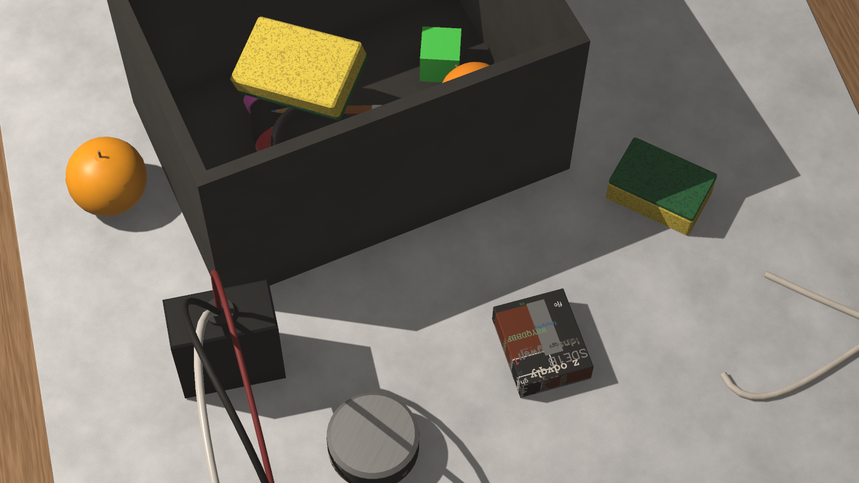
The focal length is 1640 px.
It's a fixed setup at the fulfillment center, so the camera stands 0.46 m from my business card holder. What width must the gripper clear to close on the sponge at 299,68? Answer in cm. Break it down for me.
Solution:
Depth ≈ 158.6 cm
Endpoints: (288, 106), (309, 29)
Size in pixels = √((309 - 288)² + (106 - 29)²) = 80 px
Actual size = depth × size in pixels / focal length = 158.6 × 80 / 1640 = 7.7 cm
